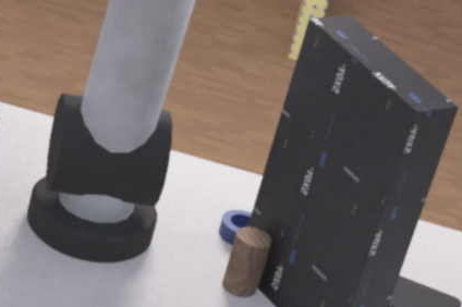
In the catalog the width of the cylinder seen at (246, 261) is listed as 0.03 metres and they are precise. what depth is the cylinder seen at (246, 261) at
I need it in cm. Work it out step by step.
Real span: about 3.0 cm (your figure)
Edge pixels: (229, 257), (262, 267)
Span in the image = sqrt((262 - 229)^2 + (267 - 257)^2) = 34 px
Focal length: about 1900 px
Distance from the camera = focal length * real span / span in the image = 1900 * 3.0 / 34 = 167.6 cm
